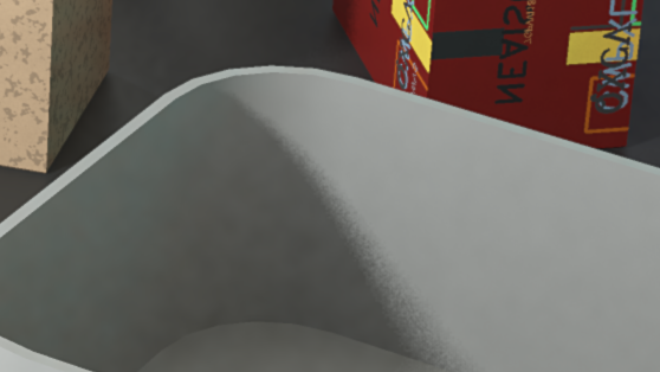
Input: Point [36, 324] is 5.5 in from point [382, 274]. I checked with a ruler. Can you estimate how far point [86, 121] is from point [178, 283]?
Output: 6.4 in
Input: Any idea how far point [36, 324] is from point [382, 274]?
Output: 5.5 in
